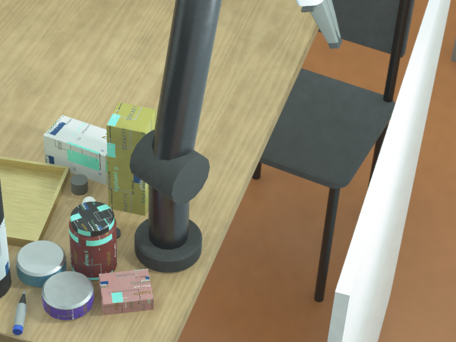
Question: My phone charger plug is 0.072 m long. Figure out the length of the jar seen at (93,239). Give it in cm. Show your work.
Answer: Distance from the camera ~ 185.9 cm
Edge pixels: (91, 202), (94, 279)
Apparent size = sqrt((94 - 91)**2 + (279 - 202)**2) = 77 px
Focal length ~ 1100 px
Real size = distance from the camera * apparent size / focal length = 185.9 * 77 / 1100 = 13.0 cm
